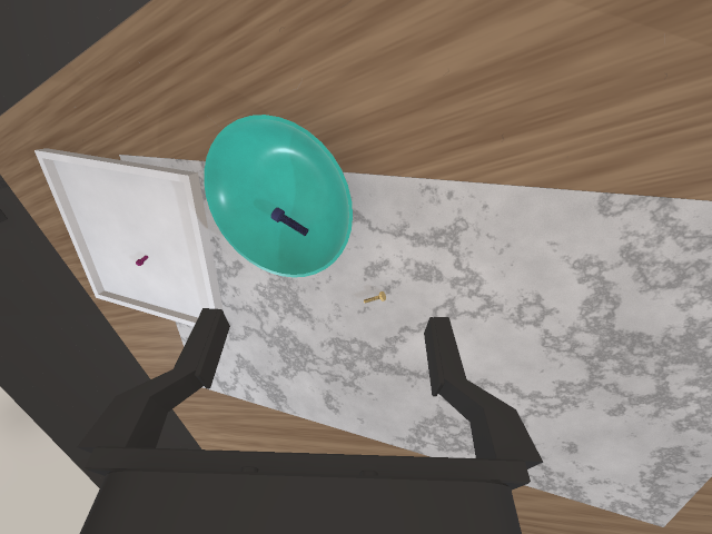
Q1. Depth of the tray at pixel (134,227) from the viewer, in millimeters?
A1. 388 millimetres

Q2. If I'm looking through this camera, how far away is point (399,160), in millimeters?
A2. 261 millimetres

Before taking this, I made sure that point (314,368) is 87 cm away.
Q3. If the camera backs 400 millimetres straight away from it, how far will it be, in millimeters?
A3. 1270 millimetres

